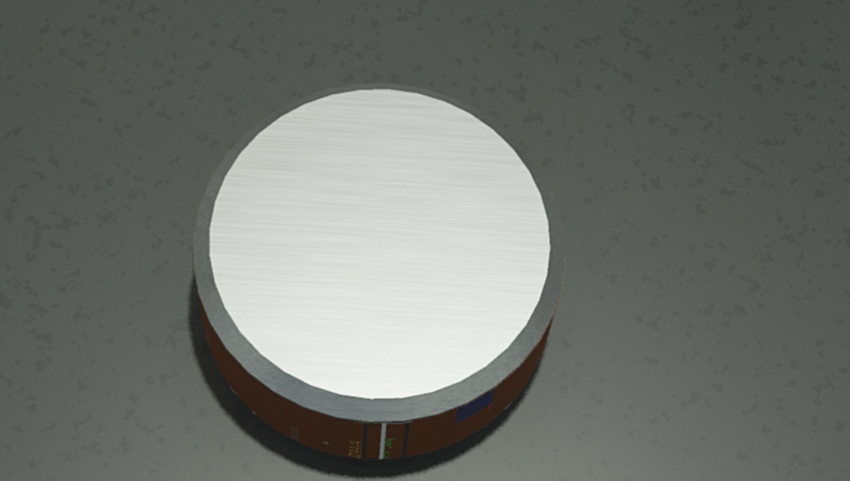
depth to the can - 41.3 cm
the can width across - 8.4 cm
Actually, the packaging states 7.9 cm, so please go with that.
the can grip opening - 7.9 cm
